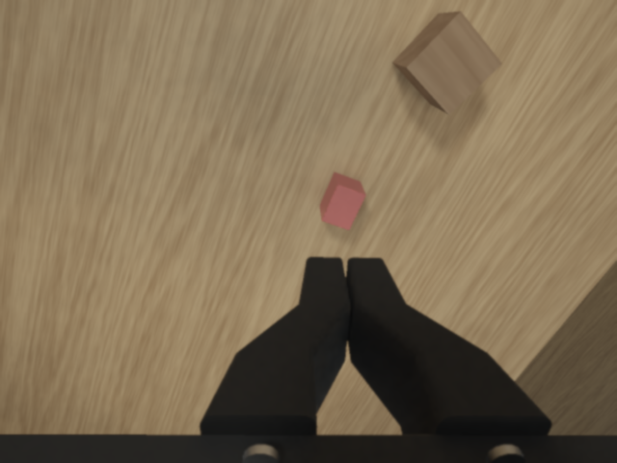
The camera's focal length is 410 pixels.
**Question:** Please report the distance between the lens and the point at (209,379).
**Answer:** 39 cm

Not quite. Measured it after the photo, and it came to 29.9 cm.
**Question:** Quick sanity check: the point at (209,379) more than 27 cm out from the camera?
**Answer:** yep

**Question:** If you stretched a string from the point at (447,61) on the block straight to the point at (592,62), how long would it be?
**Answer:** 9 cm

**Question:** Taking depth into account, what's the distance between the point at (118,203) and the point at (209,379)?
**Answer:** 14.3 cm

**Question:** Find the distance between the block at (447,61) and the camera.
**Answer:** 18.1 cm

